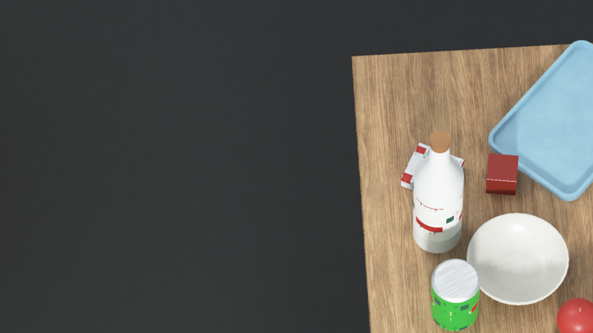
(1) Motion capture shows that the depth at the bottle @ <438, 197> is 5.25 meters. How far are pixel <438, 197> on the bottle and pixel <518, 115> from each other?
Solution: I get 0.4 meters.
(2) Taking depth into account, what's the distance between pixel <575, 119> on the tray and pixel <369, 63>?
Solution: 0.41 meters
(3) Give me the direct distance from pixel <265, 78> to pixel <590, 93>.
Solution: 1.47 meters
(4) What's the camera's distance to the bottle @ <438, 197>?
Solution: The answer is 5.25 meters.
